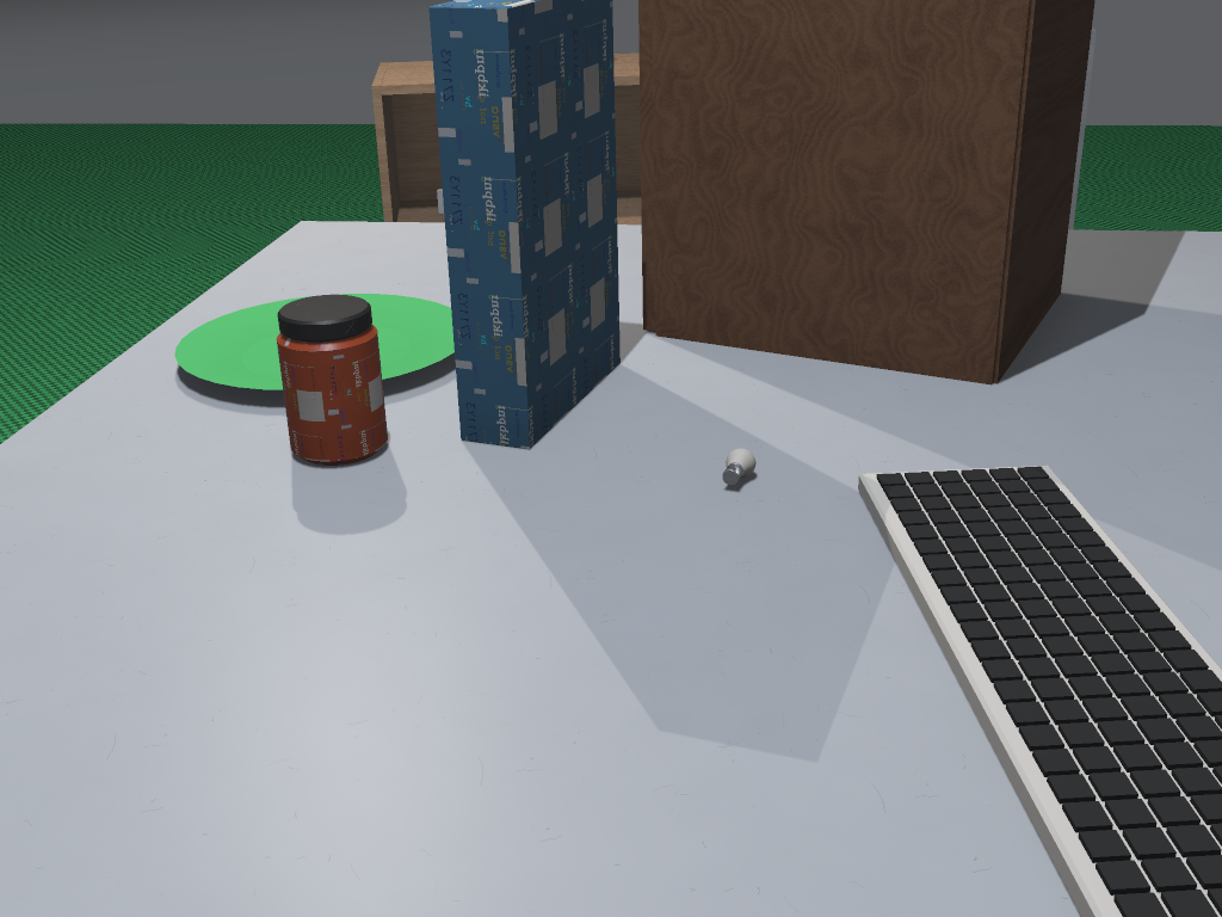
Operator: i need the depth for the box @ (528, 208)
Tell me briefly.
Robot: It's roughly 93.8 cm from the lens.
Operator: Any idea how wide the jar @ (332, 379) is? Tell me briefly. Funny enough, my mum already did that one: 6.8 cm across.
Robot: Based on your figure, 6.8 cm.
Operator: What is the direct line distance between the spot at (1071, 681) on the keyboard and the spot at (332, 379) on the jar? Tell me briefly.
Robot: I get 52.9 cm.
